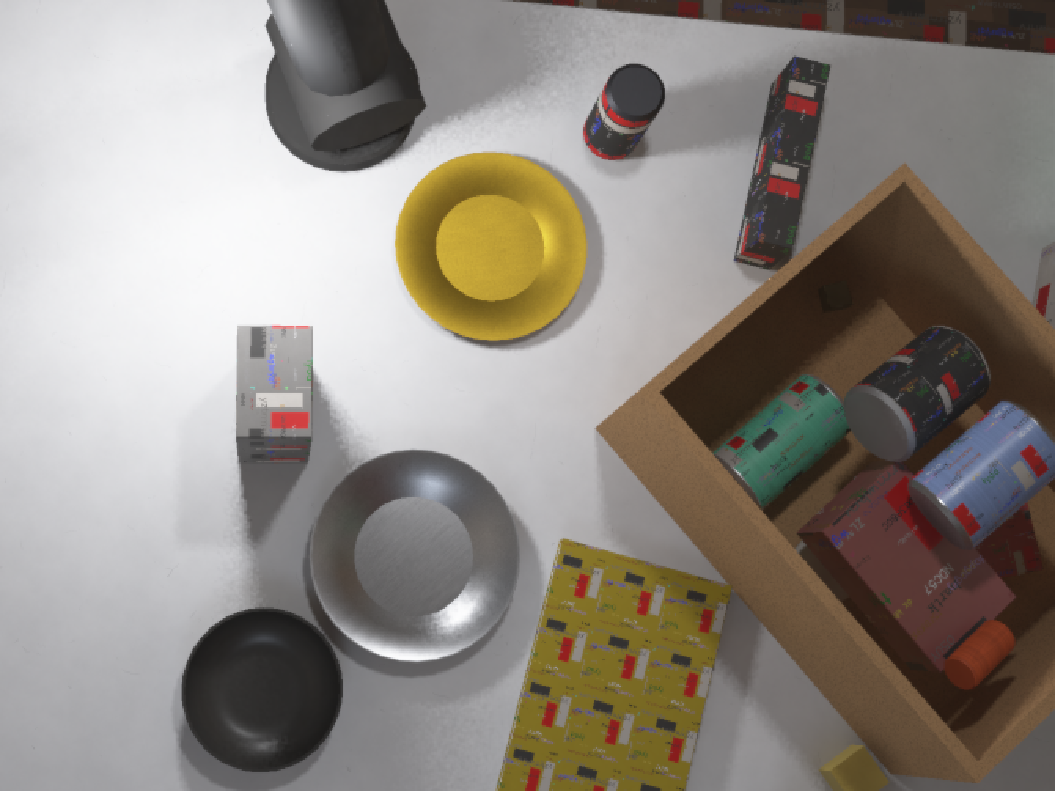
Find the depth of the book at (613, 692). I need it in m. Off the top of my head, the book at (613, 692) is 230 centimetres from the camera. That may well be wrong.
1.72 meters.
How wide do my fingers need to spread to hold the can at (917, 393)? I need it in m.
0.07 meters.
